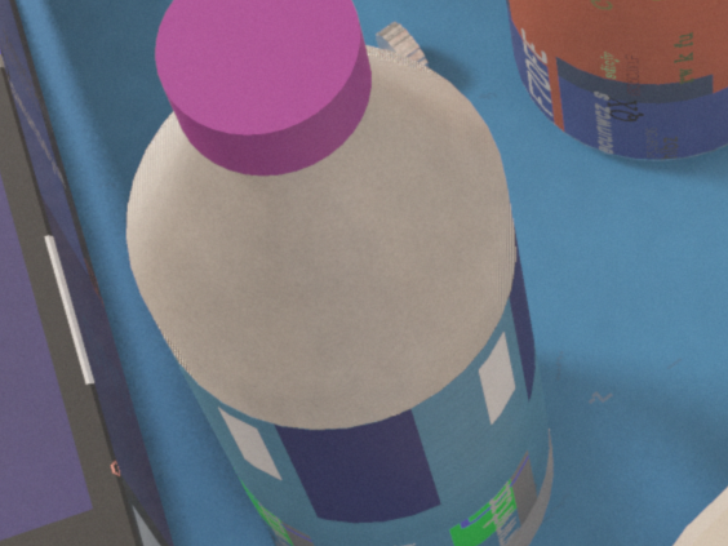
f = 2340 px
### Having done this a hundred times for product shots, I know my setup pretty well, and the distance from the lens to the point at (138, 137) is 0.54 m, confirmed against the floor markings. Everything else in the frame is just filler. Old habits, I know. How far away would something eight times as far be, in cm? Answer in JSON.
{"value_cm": 432}

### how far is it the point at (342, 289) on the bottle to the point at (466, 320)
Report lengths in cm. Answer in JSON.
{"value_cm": 2.6}

